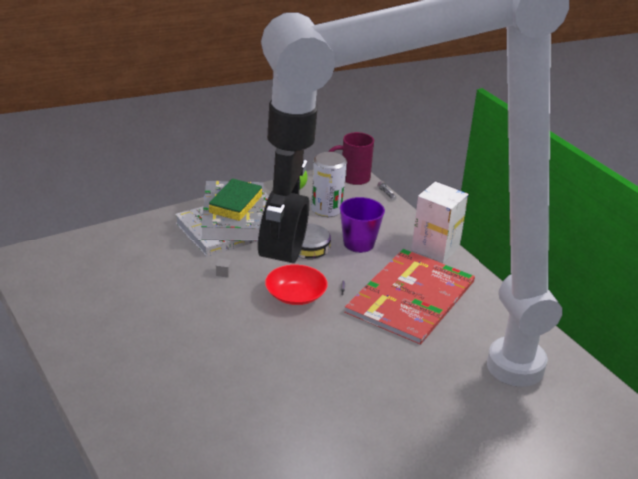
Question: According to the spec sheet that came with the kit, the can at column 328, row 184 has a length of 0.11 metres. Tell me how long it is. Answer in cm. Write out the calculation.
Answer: Real size ~ 11.0 cm (from the question)
No estimate is needed, so the answer is 11.0 cm.
